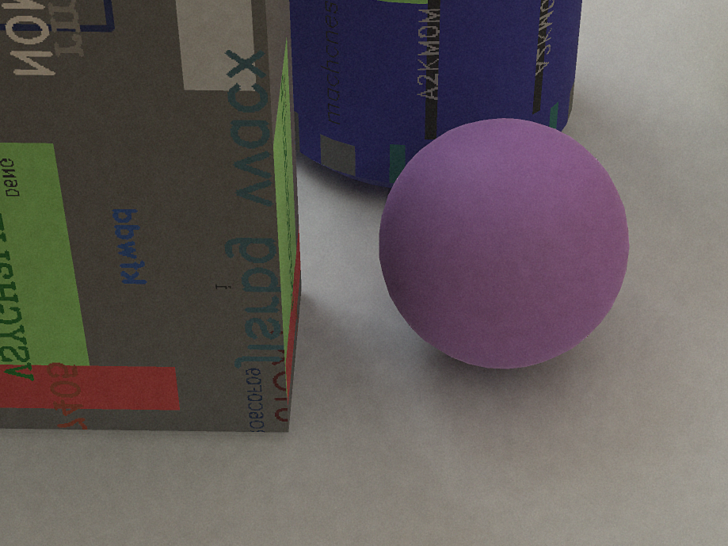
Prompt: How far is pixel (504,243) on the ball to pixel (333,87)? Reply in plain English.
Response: The segment joining pixel (504,243) on the ball and pixel (333,87) has a length of 7 cm.

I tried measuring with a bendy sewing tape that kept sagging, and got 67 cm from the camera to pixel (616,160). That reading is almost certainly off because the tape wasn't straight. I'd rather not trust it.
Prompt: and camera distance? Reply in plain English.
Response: The distance from the camera to pixel (616,160) is 35 cm.

